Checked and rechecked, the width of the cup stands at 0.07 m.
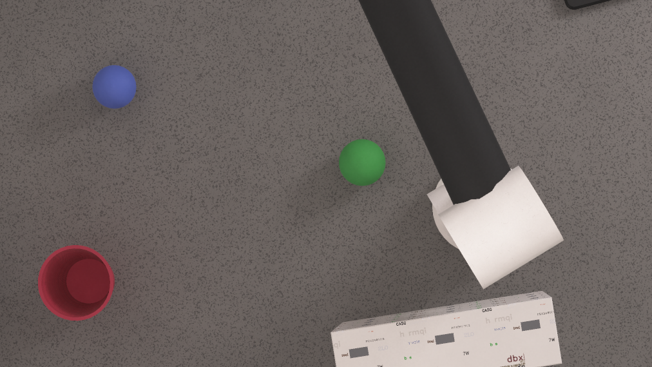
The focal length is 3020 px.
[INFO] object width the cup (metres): 0.07
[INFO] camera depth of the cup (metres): 2.74
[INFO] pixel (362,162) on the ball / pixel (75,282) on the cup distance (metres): 0.29
